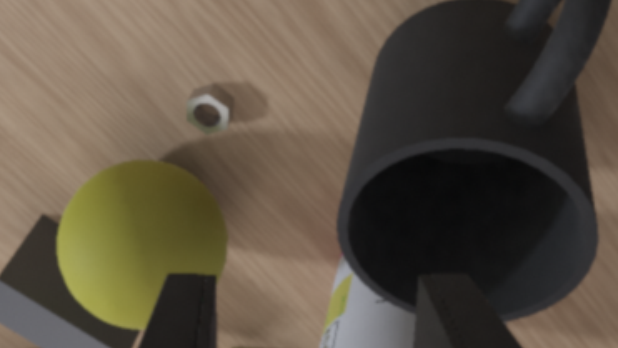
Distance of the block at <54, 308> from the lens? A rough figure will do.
Approx. 31 cm
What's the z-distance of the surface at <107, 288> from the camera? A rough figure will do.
Approx. 26 cm
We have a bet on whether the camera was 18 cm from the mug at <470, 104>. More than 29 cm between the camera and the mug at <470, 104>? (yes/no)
No
